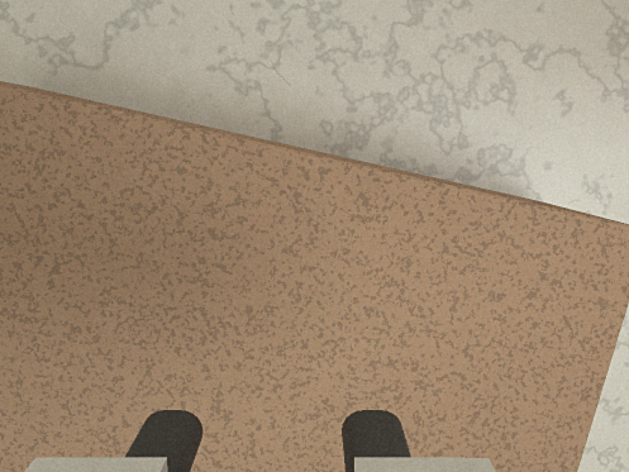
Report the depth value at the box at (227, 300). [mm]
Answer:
203
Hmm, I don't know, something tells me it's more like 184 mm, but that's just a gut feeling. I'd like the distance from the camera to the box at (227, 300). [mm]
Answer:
203
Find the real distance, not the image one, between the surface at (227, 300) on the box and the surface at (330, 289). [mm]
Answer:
37
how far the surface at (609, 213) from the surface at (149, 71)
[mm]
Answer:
241
